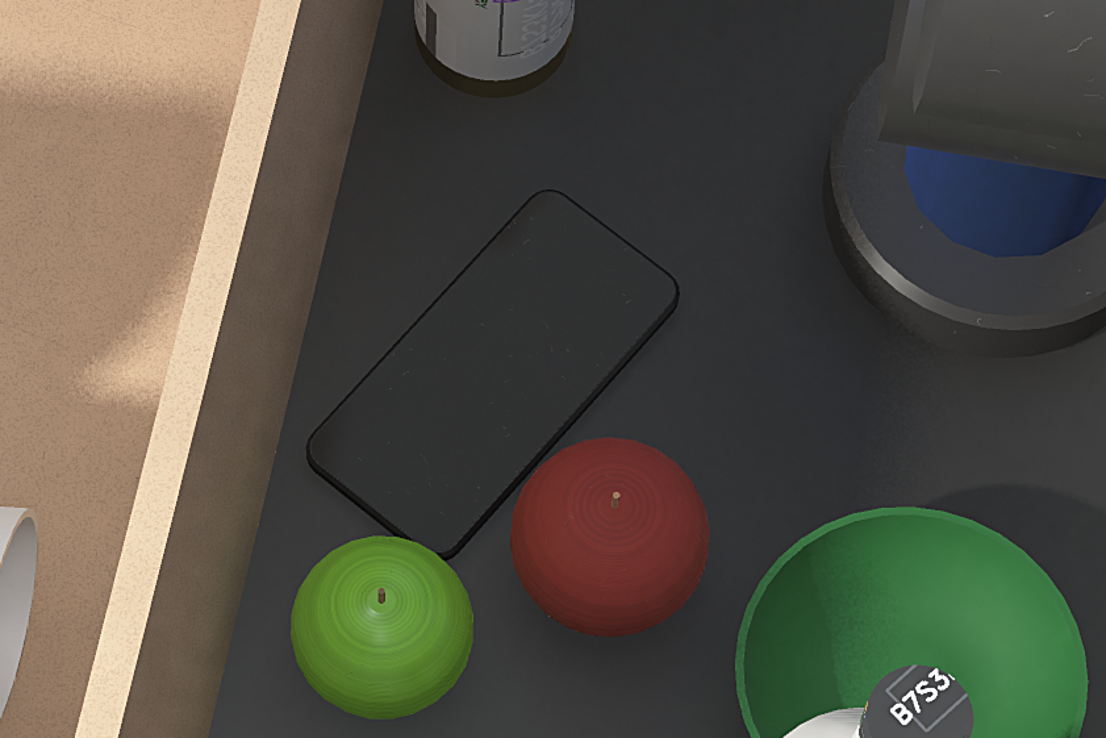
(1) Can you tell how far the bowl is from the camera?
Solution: About 1.29 m
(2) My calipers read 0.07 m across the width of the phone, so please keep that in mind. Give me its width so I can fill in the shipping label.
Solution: 0.07 m
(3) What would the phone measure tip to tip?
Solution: About 0.14 m
